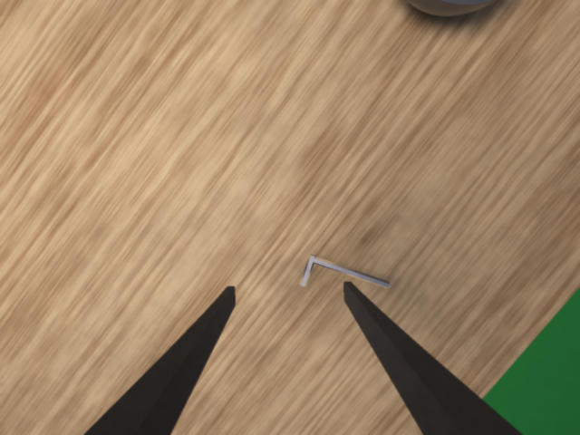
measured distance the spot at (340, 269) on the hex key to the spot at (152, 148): 19 centimeters.
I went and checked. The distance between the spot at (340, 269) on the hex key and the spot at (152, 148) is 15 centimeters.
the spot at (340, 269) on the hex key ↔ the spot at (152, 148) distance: 15 centimeters.
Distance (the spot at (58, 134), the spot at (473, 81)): 28 centimeters.
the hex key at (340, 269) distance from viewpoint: 14 centimeters.
